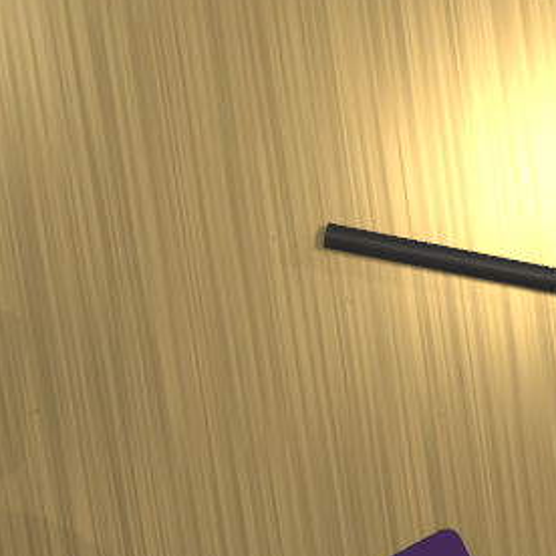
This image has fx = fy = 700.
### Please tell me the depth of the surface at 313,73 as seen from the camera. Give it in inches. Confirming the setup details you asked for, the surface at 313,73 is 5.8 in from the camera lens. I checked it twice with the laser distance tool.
5.8 in

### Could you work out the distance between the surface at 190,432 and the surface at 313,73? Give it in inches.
approximately 3.1 in

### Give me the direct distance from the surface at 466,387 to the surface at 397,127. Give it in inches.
approximately 2.3 in

